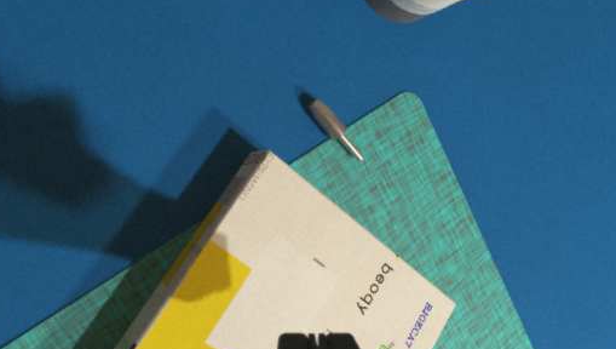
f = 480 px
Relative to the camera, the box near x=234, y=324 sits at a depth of 20 centimetres.
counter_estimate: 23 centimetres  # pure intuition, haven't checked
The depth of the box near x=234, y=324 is 20 centimetres.
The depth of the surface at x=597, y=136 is 34 centimetres.
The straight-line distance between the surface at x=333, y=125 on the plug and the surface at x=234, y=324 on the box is 10 centimetres.
